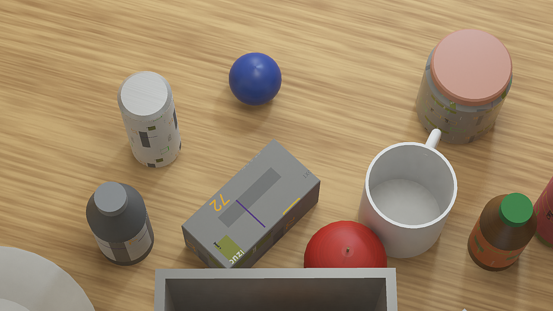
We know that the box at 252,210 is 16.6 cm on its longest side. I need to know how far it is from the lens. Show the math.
Real size = 16.6 cm (from the question)
Opposite edges: (201, 260), (301, 163)
Size in the image = sqrt((301 - 201)^2 + (260 - 163)^2) = 139 px
Focal length ≈ 1170 px
Distance from the camera = focal length * real size / size in the image = 1170 * 16.6 / 139 = 139.7 cm
